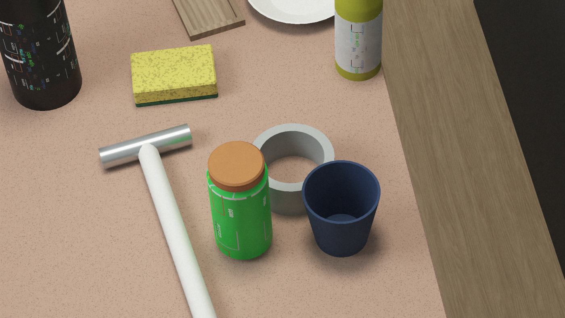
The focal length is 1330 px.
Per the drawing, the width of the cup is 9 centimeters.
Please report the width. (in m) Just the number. 0.09
